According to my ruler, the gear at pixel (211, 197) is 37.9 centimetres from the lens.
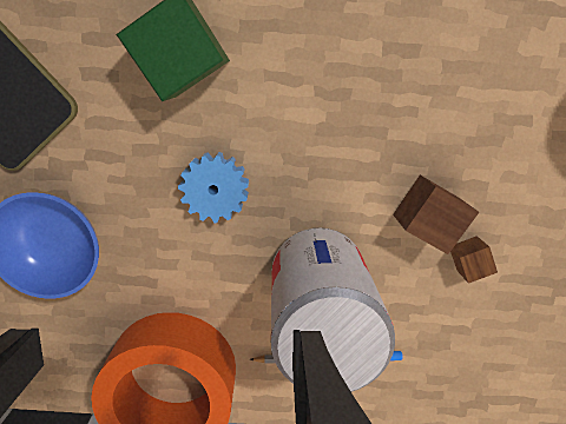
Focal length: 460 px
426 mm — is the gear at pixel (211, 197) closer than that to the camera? yes
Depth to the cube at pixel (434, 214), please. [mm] 361 mm
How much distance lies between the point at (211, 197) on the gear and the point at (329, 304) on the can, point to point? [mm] 143 mm
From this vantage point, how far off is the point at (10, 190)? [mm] 392 mm
